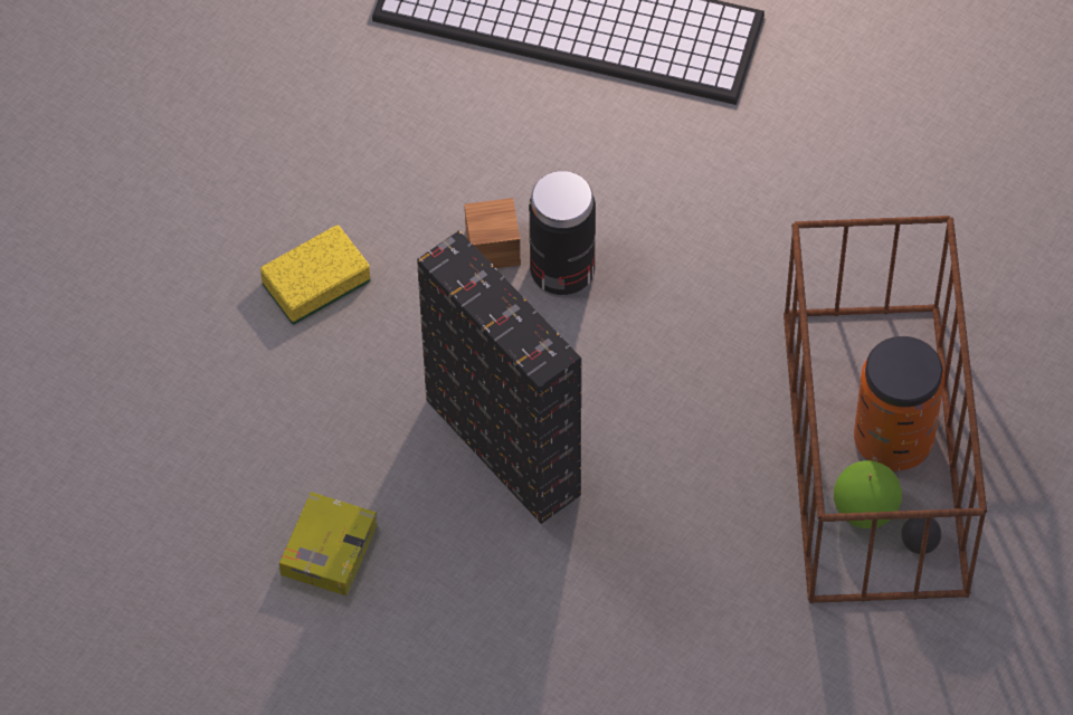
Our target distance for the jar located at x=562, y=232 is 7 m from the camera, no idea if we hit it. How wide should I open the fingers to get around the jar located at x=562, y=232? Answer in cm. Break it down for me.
Distance from the camera ~ 407.2 cm
Edges: (530, 232), (595, 232)
Size in the image = 595 - 530 = 65 px
Focal length ~ 3770 px
Actual size = distance from the camera * size in the image / focal length = 407.2 * 65 / 3770 = 7.0 cm
